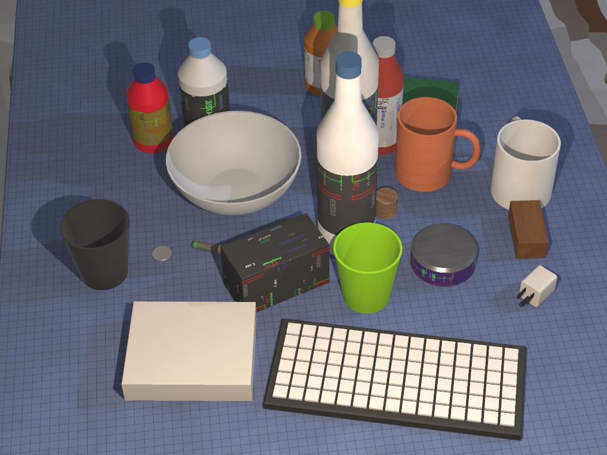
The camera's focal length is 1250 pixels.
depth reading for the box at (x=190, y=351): 1.49 m
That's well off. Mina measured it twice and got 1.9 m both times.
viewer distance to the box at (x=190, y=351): 1.9 m
